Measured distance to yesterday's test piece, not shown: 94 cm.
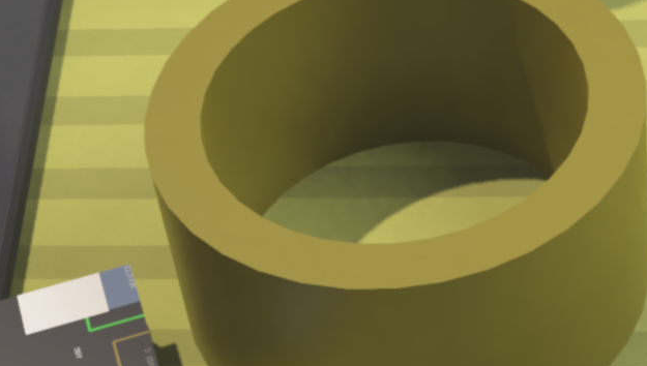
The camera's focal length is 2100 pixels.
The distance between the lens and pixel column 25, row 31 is 50 cm.
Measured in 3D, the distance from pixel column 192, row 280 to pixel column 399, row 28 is 8 cm.
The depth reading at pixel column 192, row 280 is 41 cm.
